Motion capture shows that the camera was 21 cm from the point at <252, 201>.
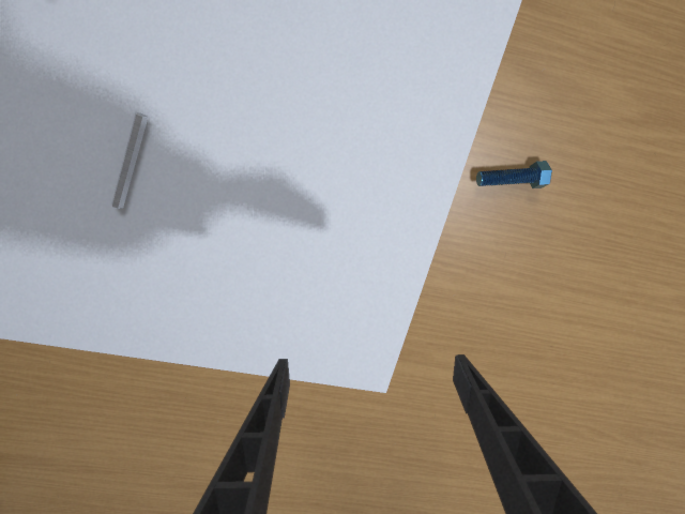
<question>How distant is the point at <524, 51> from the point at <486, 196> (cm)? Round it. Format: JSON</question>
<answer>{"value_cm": 7}</answer>
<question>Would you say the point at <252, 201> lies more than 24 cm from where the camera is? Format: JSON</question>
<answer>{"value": false}</answer>
